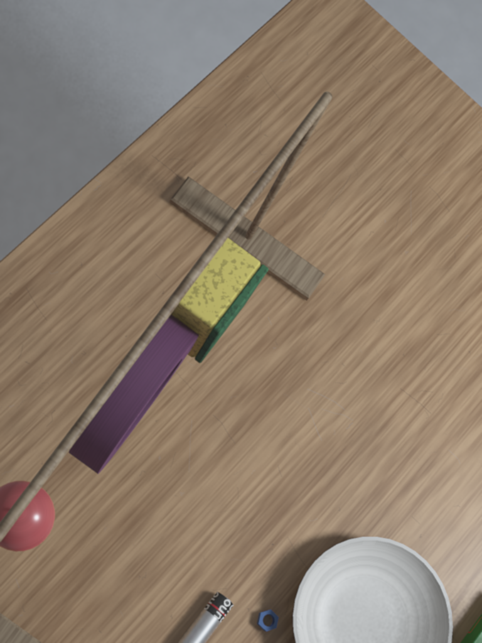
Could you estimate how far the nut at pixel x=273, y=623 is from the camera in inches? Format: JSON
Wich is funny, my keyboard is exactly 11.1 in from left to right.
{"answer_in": 35.6}
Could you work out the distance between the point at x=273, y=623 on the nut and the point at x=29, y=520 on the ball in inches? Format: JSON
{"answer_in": 13.6}
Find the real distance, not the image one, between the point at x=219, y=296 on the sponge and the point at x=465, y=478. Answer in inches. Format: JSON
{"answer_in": 15.8}
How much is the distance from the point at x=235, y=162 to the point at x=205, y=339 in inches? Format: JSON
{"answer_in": 13.8}
